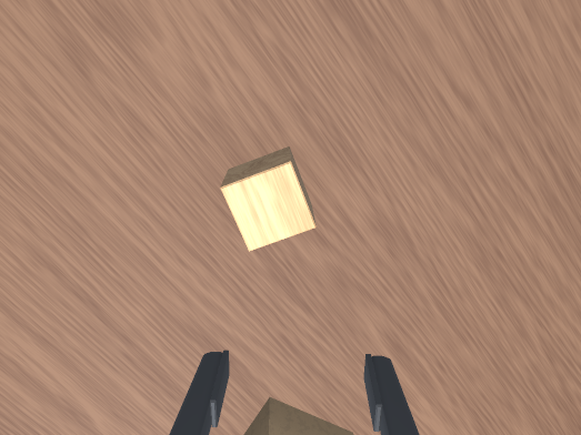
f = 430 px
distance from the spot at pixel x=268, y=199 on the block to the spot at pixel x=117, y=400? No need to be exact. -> 19 centimeters
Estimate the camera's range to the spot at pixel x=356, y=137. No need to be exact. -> 24 centimeters
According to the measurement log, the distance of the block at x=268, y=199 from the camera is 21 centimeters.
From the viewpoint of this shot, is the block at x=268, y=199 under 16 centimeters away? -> no
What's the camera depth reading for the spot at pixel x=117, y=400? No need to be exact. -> 30 centimeters
